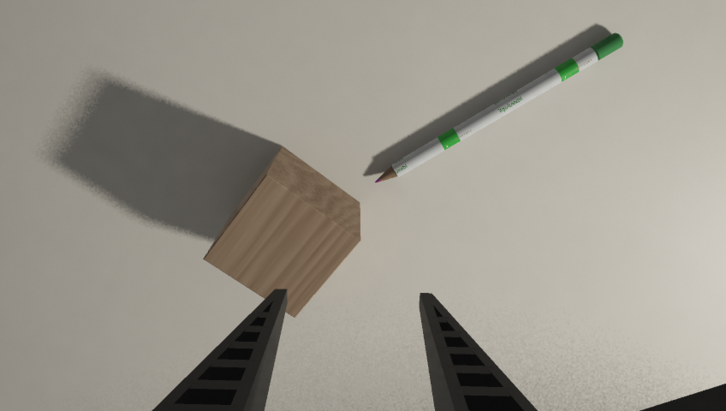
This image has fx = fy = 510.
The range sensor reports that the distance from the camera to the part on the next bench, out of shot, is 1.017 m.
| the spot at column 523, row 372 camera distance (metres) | 0.323 |
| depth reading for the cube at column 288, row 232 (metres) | 0.232 |
